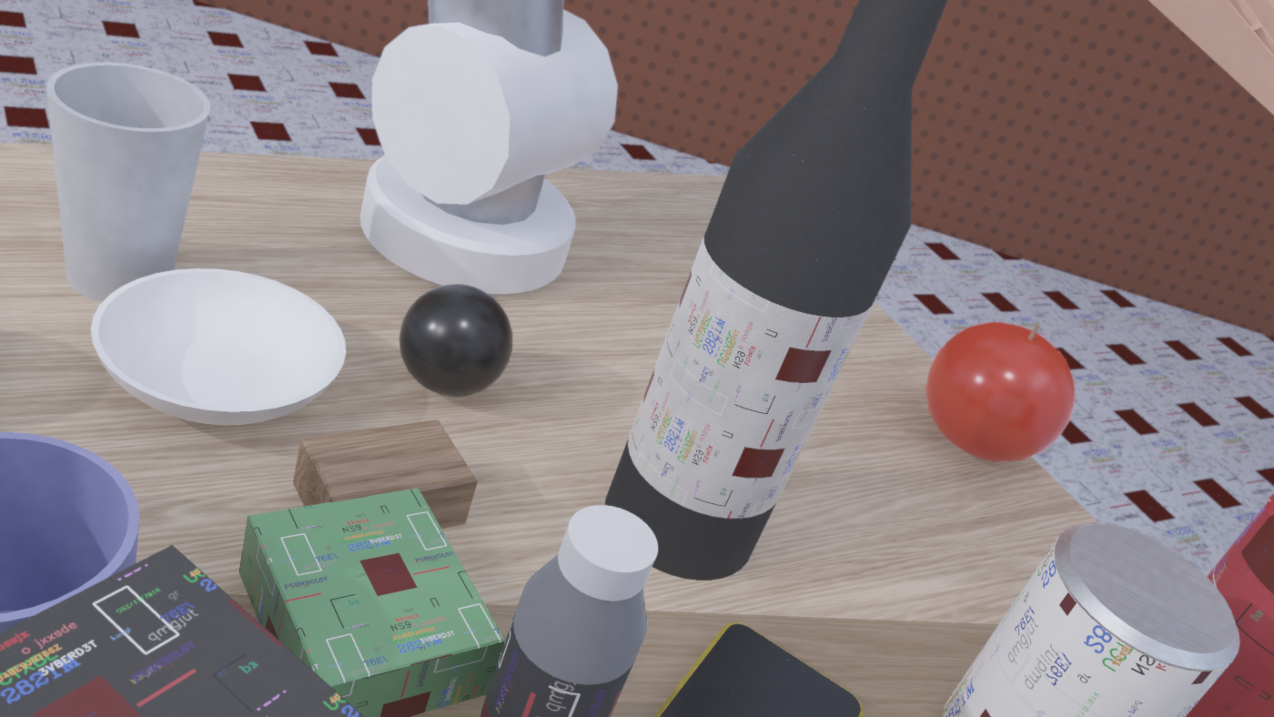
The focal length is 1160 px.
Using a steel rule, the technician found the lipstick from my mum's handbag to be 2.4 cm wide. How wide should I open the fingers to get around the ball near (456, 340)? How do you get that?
Distance ≈ 56.8 cm
Endpoints: (416, 300), (496, 380)
Apparent span = √((496 - 416)² + (380 - 300)²) = 113 px
Real span = distance · apparent span / focal length = 56.8 · 113 / 1160 = 5.5 cm
